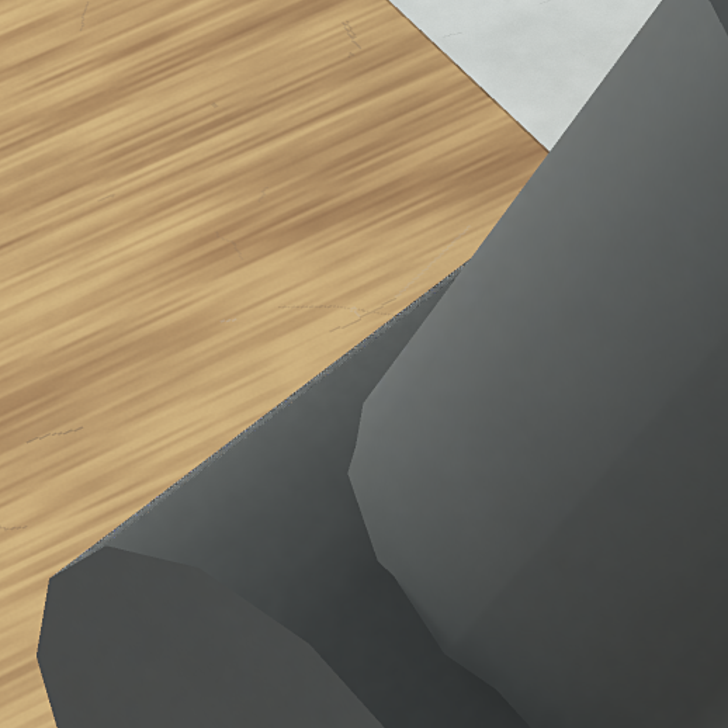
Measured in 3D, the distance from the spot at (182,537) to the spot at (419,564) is 1.5 inches.
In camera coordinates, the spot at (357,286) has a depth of 39.2 inches.
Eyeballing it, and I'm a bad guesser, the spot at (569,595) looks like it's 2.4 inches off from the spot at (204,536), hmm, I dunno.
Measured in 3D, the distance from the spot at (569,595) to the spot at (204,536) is 2.5 inches.
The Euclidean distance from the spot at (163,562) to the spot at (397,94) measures 17.2 inches.
